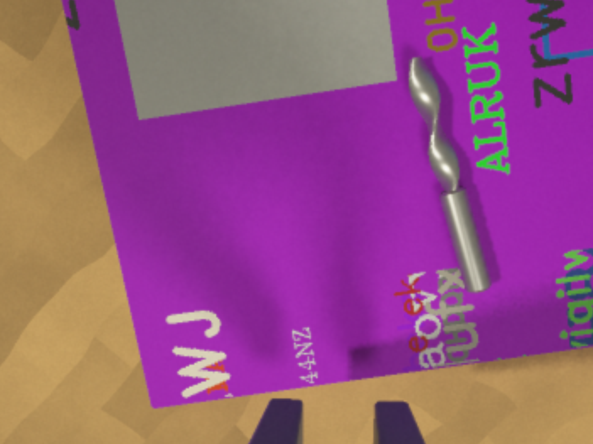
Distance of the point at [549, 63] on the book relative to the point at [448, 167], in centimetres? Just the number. 4.1
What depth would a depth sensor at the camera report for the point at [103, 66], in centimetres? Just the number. 18.6
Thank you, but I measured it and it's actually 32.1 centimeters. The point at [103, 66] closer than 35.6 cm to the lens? yes
